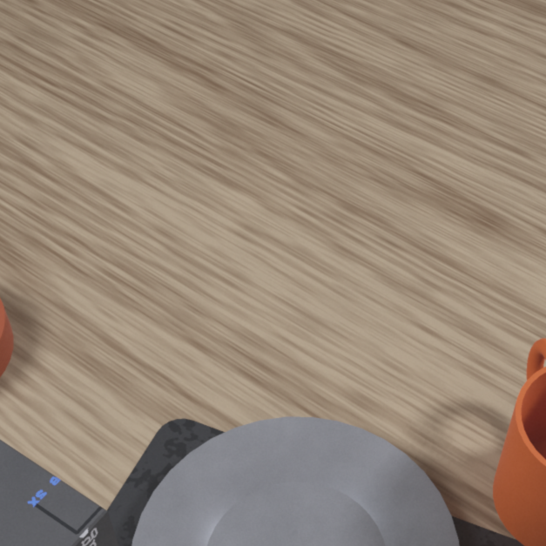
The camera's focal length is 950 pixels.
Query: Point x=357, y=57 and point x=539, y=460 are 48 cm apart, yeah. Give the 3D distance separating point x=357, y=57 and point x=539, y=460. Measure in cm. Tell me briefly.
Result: Straight line: 48 cm.
